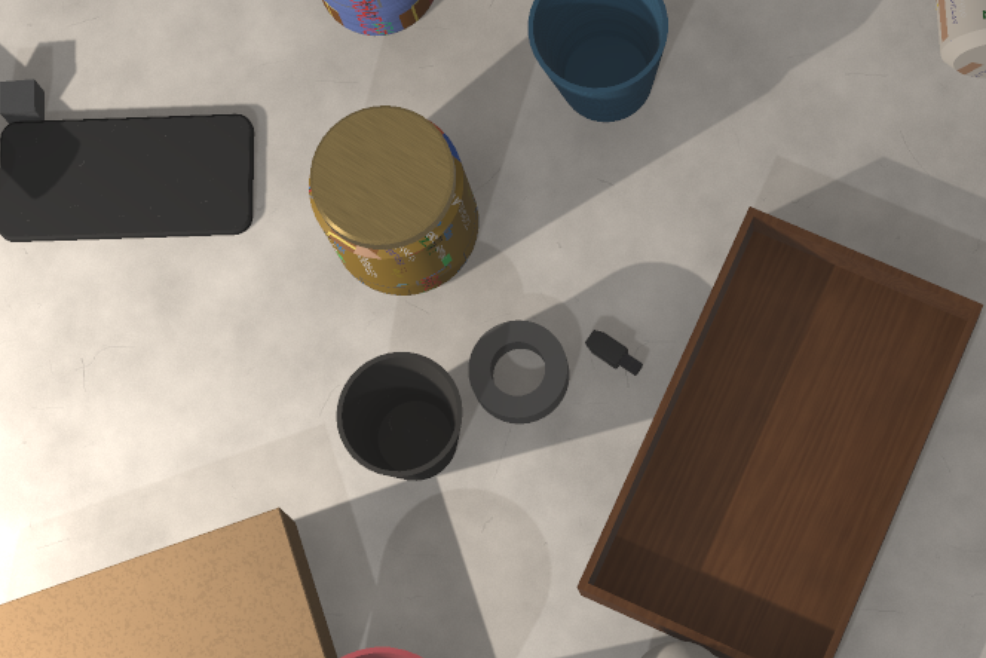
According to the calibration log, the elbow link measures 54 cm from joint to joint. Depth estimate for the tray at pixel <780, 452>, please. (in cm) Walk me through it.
Physical size ≈ 14.8 cm
Edge pixels: (661, 400), (899, 502)
Apparent size = sqrt((899 - 661)^2 + (502 - 400)^2) = 259 px
Focal length ≈ 2700 px
Distance from the camera = focal length * physical size / apparent size = 2700 * 14.8 / 259 = 154.3 cm
